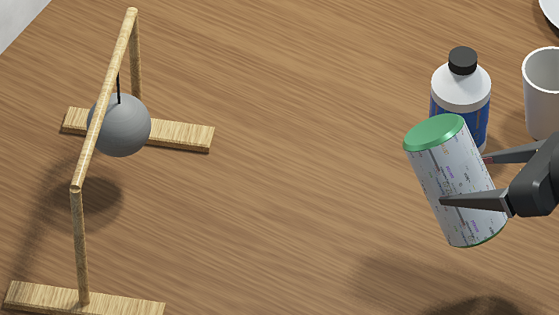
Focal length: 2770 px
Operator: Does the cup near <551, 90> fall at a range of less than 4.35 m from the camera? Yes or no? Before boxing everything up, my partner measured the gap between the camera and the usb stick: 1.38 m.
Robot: Yes.
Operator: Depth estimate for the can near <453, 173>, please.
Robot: 2.69 m.
